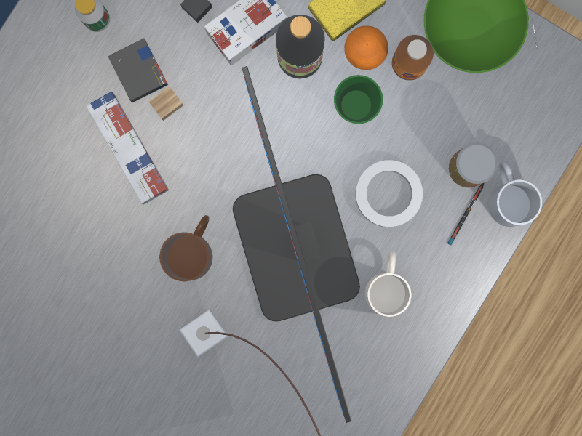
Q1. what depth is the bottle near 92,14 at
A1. It's 7.5 ft away.

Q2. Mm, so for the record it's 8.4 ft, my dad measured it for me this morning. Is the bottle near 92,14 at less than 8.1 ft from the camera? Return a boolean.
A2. False

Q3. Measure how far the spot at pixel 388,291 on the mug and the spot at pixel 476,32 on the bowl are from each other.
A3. Straight line: 1.7 ft.

